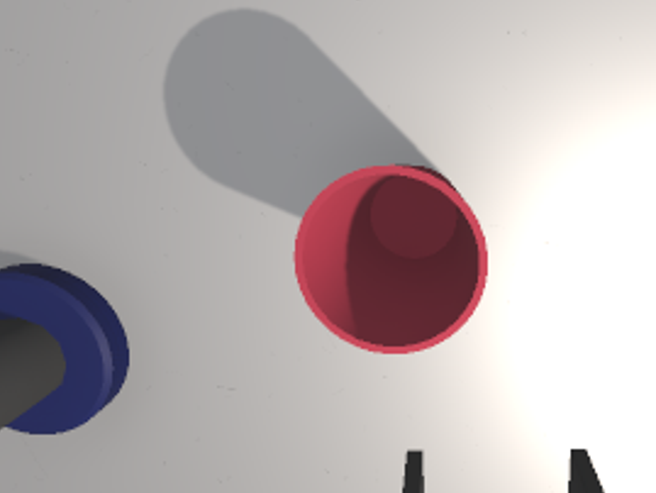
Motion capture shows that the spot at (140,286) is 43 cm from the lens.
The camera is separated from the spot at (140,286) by 43 cm.
